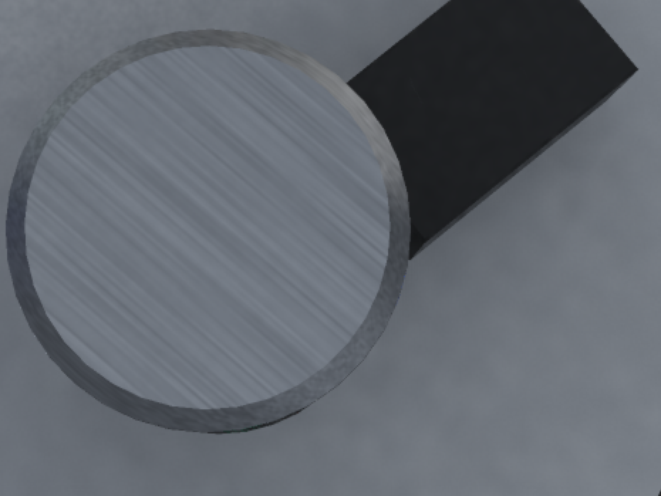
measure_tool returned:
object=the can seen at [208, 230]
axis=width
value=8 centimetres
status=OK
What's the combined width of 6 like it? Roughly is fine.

48 centimetres

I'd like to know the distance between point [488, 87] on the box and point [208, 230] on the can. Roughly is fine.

Roughly 11 centimetres

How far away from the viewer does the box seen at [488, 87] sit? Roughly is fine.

Roughly 44 centimetres

